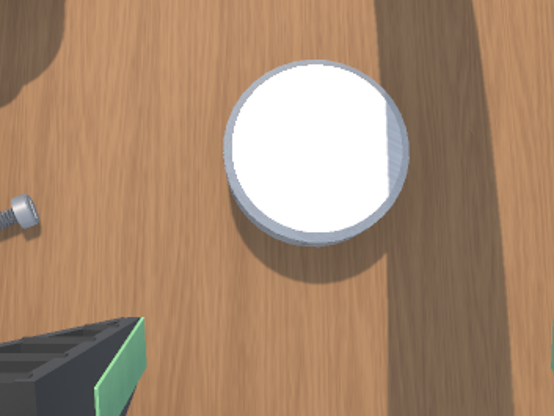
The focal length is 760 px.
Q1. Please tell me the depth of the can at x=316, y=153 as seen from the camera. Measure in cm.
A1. 34cm

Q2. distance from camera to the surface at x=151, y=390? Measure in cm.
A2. 36cm

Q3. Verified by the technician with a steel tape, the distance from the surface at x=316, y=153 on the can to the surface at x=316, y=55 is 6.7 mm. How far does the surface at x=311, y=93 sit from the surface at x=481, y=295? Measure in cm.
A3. 12.9cm

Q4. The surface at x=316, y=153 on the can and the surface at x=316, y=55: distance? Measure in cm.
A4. It looks closer to 6.7cm, so I'd double-check that 6.7 mm.

